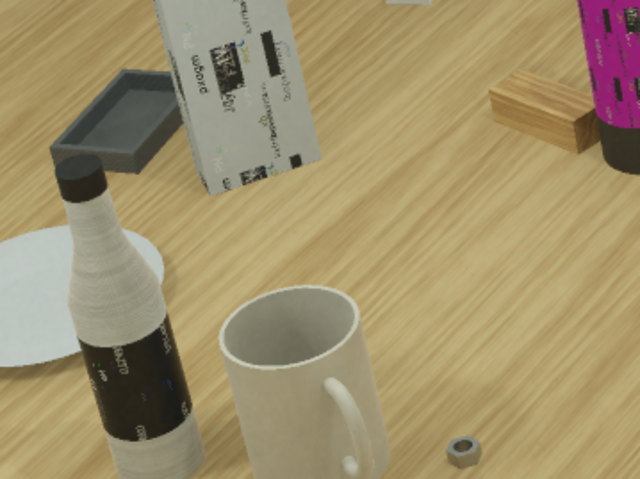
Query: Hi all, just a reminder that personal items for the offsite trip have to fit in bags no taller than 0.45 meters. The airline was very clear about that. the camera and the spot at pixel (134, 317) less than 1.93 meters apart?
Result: Yes
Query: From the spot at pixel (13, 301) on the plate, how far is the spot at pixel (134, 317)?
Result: 0.31 meters
